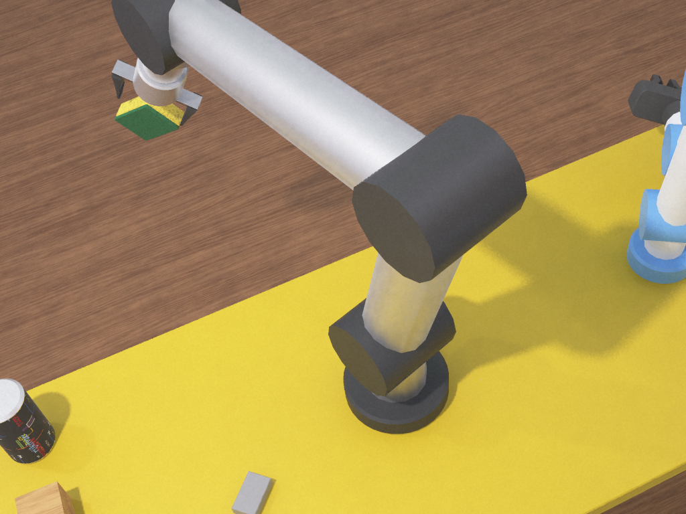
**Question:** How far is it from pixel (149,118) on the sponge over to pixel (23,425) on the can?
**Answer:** 49 centimetres

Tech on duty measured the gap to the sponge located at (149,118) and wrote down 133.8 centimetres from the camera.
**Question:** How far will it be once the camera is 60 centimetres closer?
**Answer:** 73.8 centimetres

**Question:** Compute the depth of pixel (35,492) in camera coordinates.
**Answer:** 110.5 centimetres

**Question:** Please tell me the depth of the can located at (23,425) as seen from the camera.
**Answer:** 112.6 centimetres

